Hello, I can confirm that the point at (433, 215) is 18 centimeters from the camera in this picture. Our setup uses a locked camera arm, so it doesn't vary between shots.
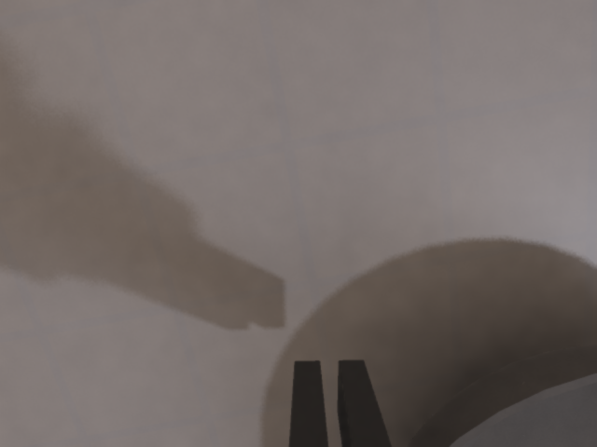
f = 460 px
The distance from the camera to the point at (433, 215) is 18 centimeters.
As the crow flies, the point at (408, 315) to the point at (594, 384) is 9.1 centimeters.
